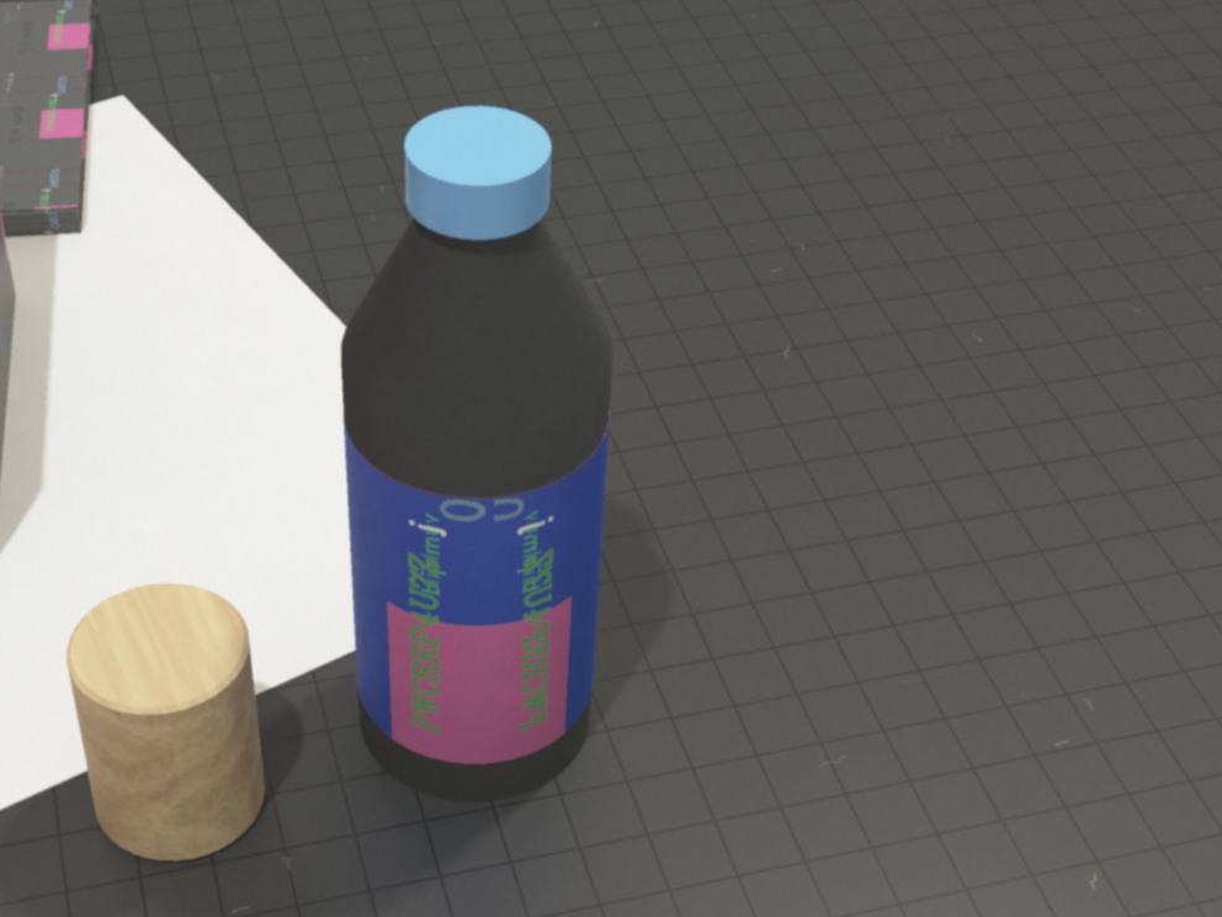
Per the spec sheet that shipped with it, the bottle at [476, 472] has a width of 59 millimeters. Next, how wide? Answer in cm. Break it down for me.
Actual size = 5.9 cm (your figure)
So the width is 5.9 cm.
